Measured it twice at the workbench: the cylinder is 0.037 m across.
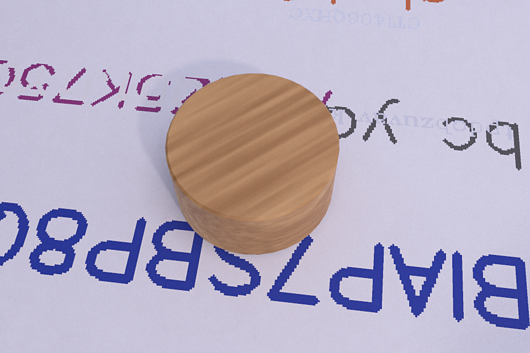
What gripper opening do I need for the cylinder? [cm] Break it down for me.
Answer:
Physical size ~ 3.7 cm (your figure)
Answer: 3.7 cm
